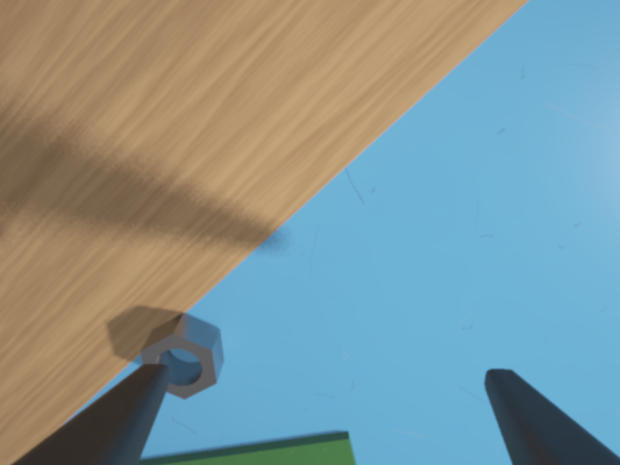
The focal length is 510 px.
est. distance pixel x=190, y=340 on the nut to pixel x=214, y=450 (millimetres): 51
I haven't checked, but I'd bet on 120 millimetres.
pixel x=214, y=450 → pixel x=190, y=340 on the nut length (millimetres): 51
